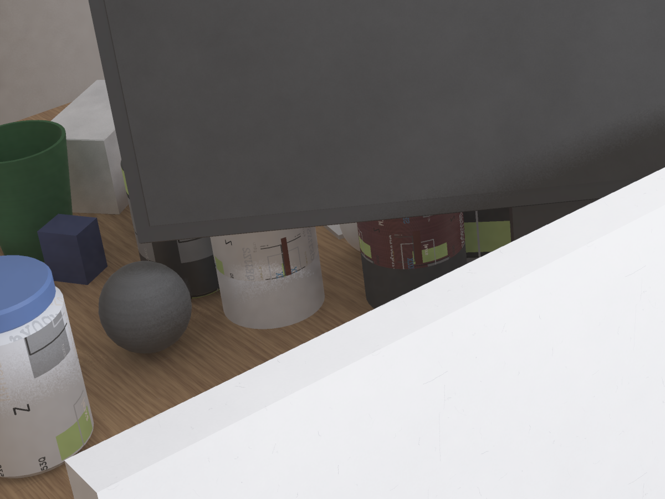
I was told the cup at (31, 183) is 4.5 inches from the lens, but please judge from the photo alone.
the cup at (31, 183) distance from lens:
42.2 inches.
